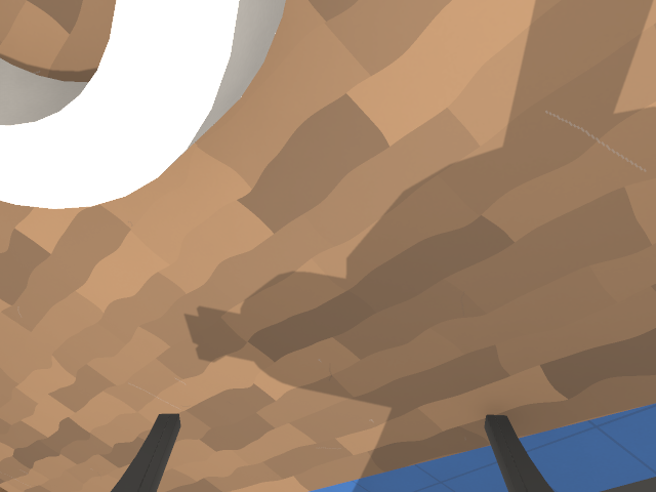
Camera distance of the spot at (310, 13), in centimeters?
9.2

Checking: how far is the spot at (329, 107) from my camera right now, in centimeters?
10.2

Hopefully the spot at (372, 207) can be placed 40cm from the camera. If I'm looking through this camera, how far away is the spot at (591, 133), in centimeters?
9.2

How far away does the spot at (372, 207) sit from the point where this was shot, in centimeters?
11.4

